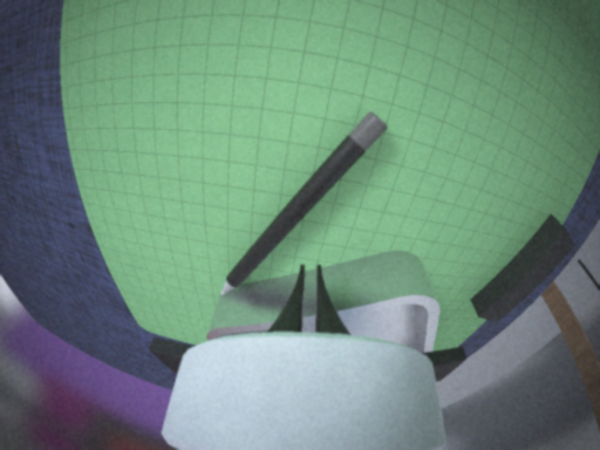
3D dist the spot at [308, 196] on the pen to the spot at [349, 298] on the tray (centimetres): 5.9
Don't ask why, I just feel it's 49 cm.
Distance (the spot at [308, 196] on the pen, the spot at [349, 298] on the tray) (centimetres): 5.9
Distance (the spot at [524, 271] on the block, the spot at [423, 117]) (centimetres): 14.4
